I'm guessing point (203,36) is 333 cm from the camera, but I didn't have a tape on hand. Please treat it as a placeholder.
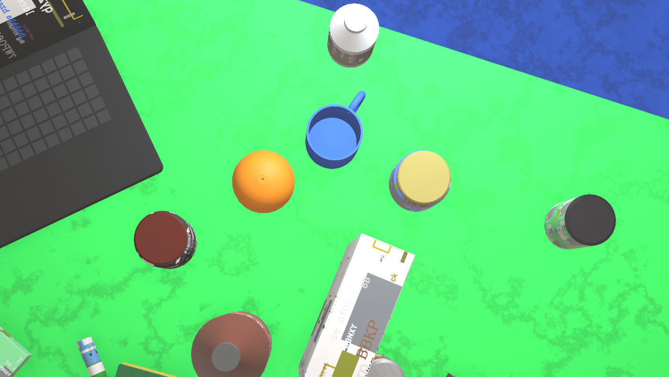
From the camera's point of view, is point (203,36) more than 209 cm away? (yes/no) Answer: no
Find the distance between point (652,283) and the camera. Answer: ~152 cm
